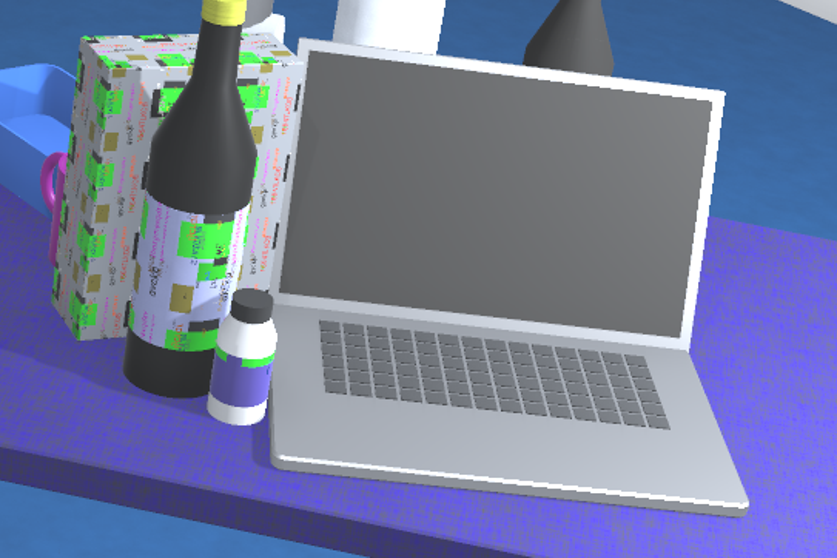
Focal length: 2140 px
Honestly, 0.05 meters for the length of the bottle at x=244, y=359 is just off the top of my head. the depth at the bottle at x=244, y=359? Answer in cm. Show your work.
True span ~ 9.9 cm
Opposite edges: (233, 422), (254, 288)
Span in pixels = sqrt((254 - 233)**2 + (422 - 288)**2) = 136 px
Depth = focal length * true span / span in pixels = 2140 * 9.9 / 136 = 155.8 cm
